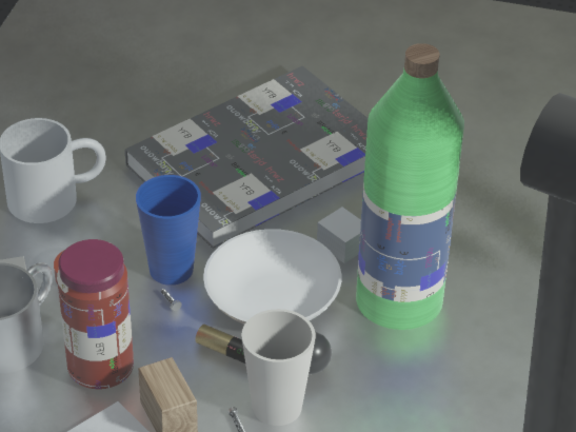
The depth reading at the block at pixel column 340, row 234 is 1.74 meters.
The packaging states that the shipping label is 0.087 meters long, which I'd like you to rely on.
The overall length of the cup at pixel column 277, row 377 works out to 0.11 meters.
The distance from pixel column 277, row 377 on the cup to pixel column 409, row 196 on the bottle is 0.21 meters.
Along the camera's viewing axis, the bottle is 1.55 meters out.
